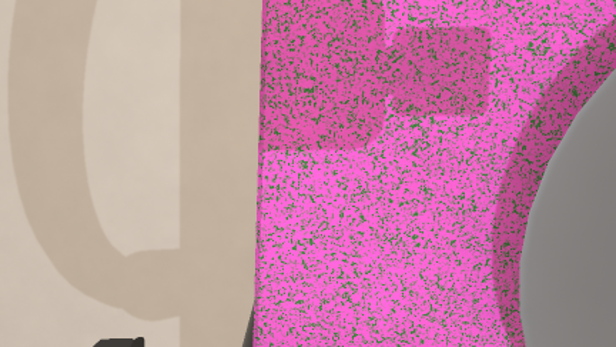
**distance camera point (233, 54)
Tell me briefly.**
Somewhere near 107.1 cm.

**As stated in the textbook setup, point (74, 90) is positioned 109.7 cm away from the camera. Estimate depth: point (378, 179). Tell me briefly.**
Depth: 24.3 cm.

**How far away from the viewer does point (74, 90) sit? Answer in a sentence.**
That's given as 109.7 cm.

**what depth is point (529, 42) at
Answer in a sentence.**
It's 22.8 cm away.

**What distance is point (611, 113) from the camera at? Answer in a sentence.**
The depth is 21.4 cm.

